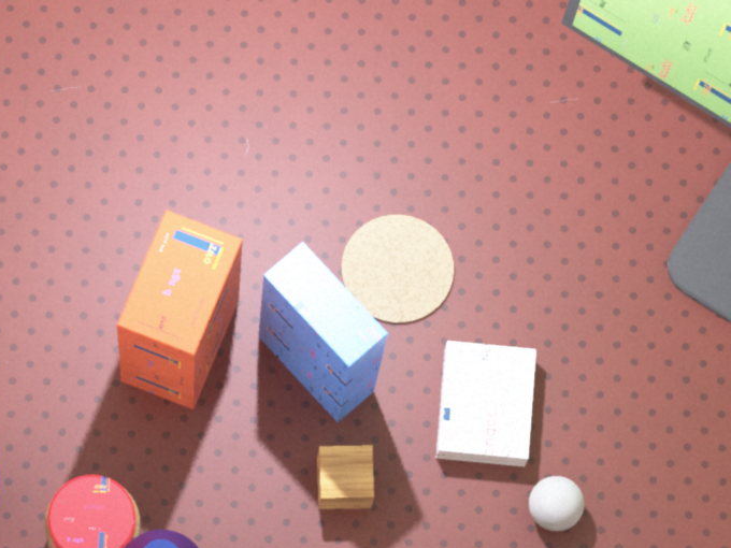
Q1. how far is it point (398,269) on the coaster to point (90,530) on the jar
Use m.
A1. 0.35 m

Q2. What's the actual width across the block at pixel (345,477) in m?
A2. 0.04 m

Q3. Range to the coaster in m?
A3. 2.42 m

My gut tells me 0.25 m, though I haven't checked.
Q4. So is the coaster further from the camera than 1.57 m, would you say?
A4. Yes

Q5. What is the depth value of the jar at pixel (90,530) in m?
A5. 2.27 m

